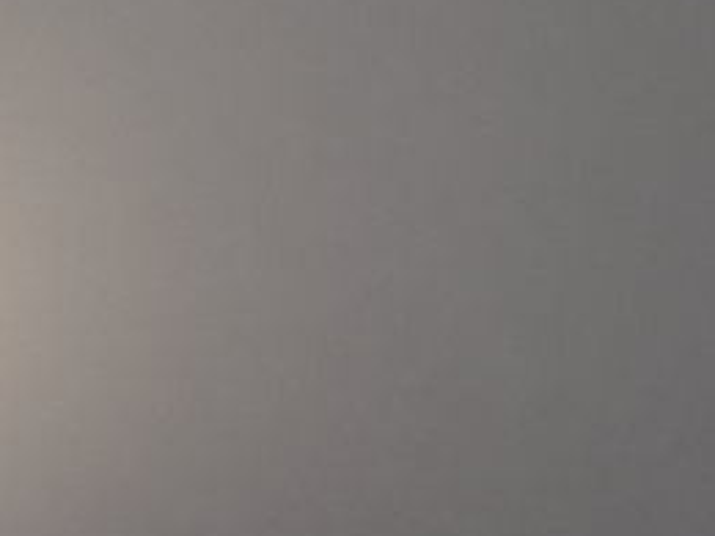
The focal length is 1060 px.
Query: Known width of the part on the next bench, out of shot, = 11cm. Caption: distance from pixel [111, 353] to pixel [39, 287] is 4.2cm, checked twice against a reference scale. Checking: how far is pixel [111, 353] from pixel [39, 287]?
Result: 4.2cm.
